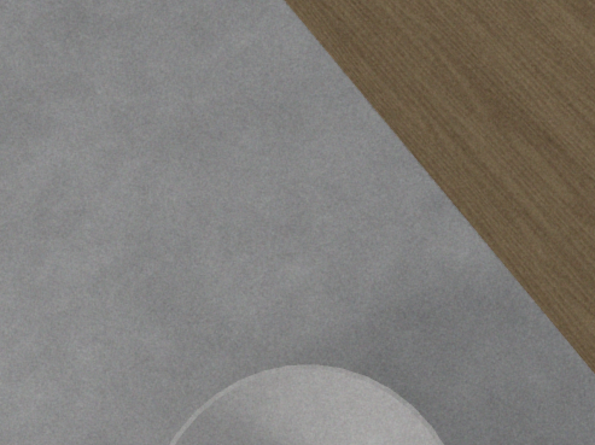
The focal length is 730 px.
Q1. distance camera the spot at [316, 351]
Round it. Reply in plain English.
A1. That's 50 cm.

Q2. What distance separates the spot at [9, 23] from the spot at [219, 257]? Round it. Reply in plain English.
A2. Straight line: 30 cm.

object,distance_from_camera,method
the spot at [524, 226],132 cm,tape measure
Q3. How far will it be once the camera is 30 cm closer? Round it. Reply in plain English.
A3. It works out to 102 cm.

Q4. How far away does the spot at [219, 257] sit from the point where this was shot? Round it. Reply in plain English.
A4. 54 cm.

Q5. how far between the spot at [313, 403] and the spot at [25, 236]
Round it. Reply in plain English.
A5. 26 cm

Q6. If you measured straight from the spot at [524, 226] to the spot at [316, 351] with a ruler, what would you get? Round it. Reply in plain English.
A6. Straight line: 92 cm.

